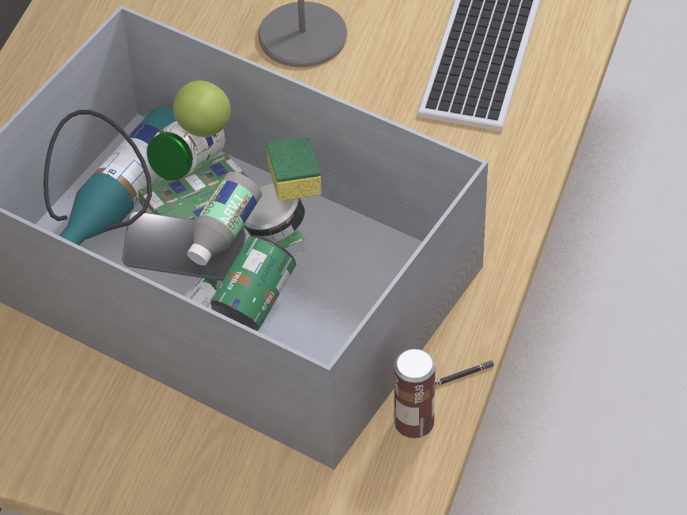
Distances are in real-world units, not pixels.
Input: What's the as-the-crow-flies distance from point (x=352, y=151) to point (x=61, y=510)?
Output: 0.65 meters
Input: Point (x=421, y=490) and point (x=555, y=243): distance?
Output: 1.45 meters
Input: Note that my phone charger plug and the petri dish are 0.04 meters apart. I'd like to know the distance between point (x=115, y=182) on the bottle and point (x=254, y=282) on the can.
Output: 0.34 meters
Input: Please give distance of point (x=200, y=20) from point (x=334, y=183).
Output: 0.44 meters
